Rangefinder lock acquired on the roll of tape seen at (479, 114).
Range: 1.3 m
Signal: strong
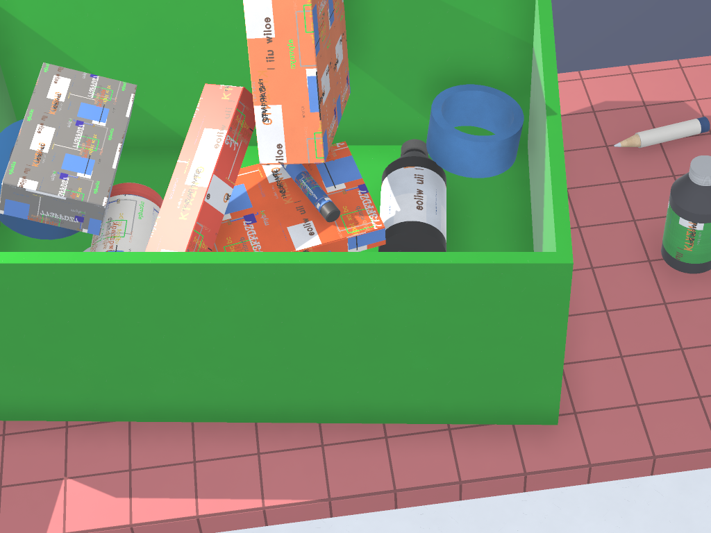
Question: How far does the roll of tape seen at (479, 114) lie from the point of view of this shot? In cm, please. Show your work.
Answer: Distance = 130.0 cm (as stated)
Answer: 130.0 cm
